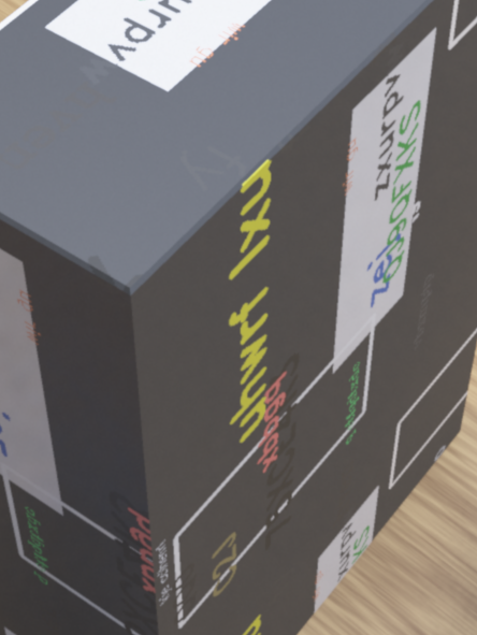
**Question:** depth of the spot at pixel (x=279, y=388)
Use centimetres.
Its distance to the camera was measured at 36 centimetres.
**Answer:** The depth of the spot at pixel (x=279, y=388) is 36 centimetres.

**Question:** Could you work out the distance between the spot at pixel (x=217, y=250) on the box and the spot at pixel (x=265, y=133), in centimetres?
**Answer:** Straight-line distance, the spot at pixel (x=217, y=250) on the box to the spot at pixel (x=265, y=133): 2.4 centimetres.

